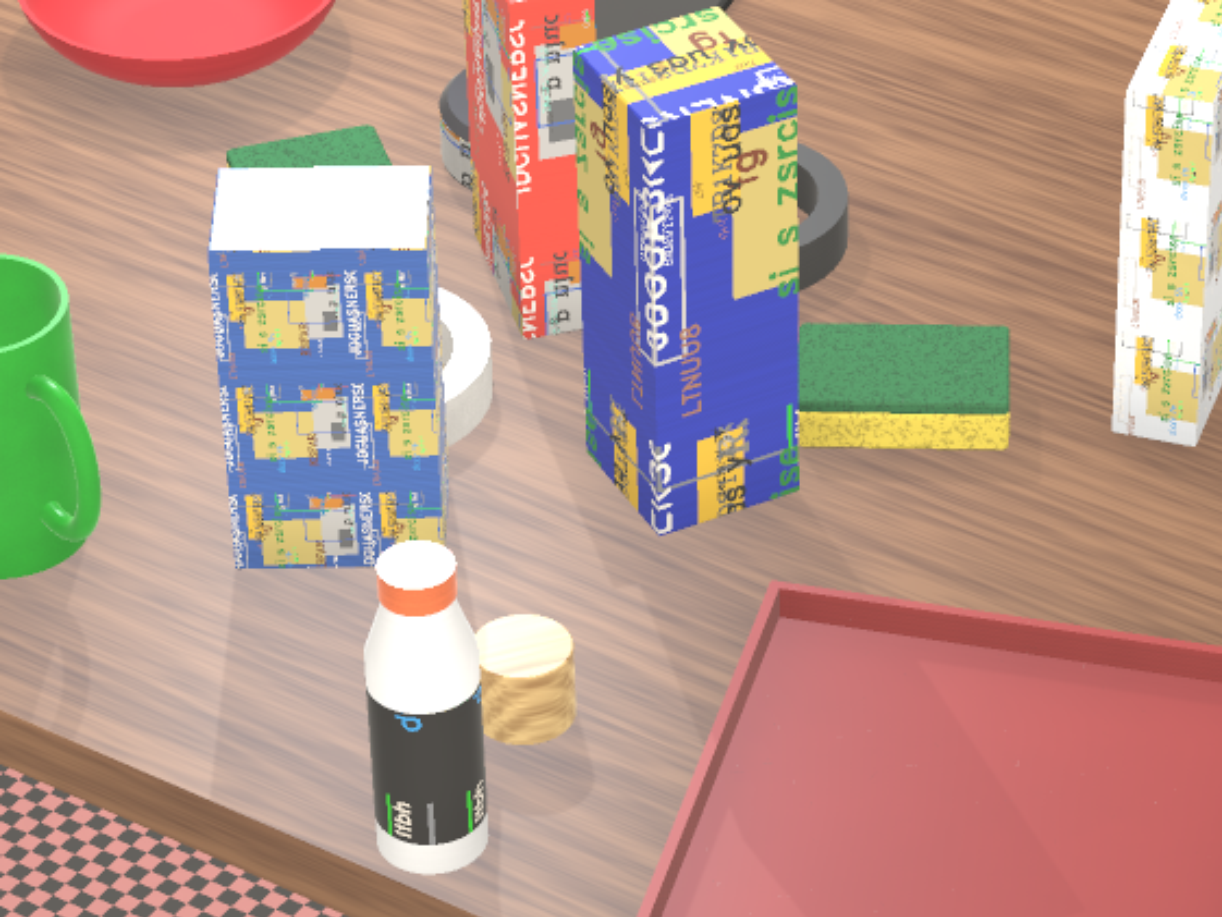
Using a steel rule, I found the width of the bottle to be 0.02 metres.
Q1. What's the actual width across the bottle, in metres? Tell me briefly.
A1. It's 0.02 metres, as stated.

